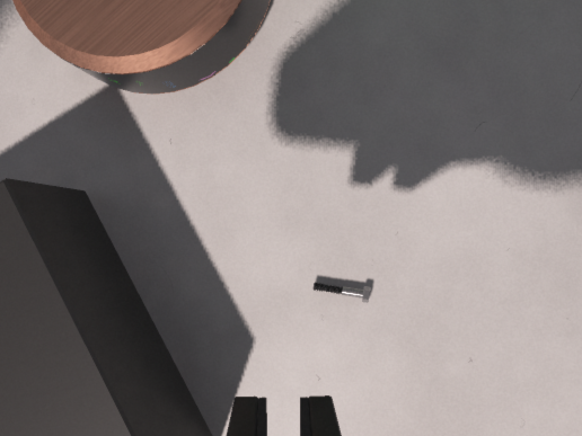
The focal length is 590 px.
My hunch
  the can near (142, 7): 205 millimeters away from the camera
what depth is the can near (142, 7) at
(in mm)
176 millimeters or so.
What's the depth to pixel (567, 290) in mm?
Approximately 191 millimeters.
